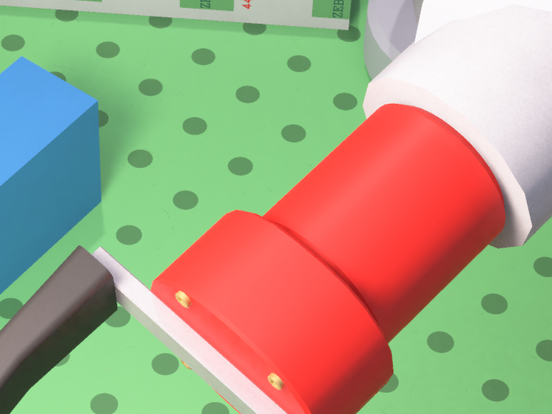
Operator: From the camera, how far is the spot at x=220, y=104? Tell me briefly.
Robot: Roughly 100.1 centimetres from the viewpoint.
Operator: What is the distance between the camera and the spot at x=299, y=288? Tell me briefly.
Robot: 52.2 centimetres, roughly.
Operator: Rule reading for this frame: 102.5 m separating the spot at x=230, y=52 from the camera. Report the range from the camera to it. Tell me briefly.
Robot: 102.5 m can't be right. It looks like about 102.5 centimetres.
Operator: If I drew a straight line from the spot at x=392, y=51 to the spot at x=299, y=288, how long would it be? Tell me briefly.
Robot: About 47.4 centimetres.
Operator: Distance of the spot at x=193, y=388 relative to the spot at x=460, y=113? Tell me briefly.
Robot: Just about 36.7 centimetres.
